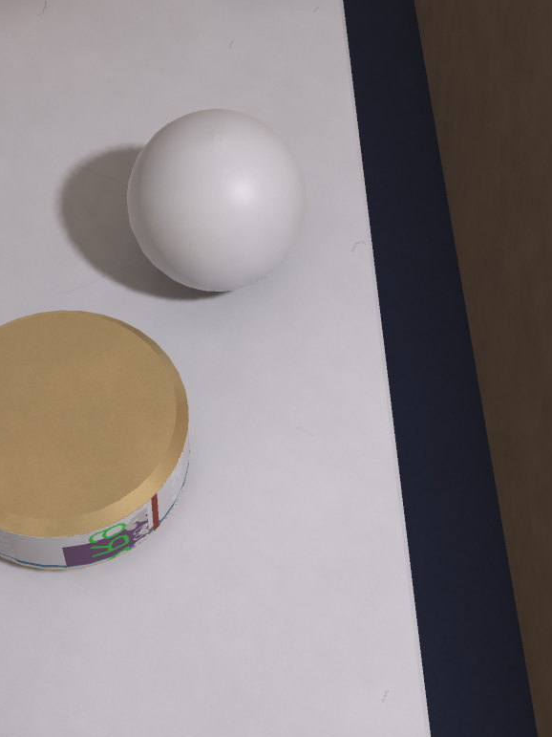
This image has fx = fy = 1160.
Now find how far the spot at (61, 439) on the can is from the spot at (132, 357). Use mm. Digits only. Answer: 38
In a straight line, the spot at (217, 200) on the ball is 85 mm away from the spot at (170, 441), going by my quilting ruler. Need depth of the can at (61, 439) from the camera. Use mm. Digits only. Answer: 369
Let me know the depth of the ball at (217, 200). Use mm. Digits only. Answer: 394
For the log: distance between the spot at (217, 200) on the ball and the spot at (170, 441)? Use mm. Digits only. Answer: 85
